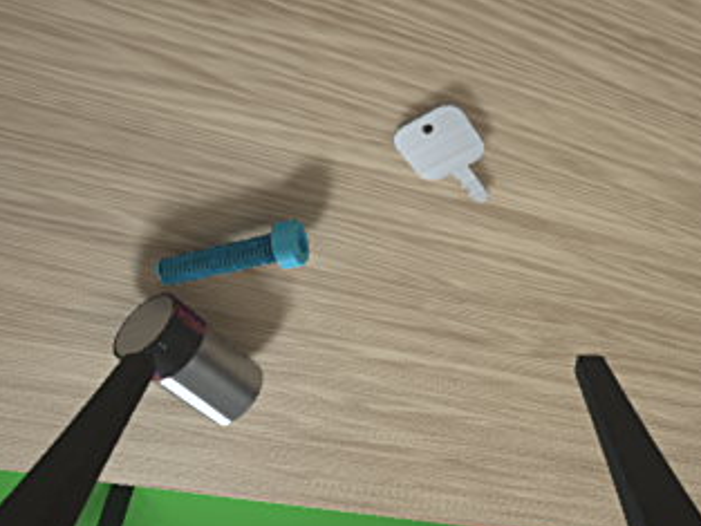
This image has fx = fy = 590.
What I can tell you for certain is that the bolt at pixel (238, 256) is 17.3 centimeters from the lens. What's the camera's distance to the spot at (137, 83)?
14.5 centimeters
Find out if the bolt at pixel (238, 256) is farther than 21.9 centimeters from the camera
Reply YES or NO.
NO
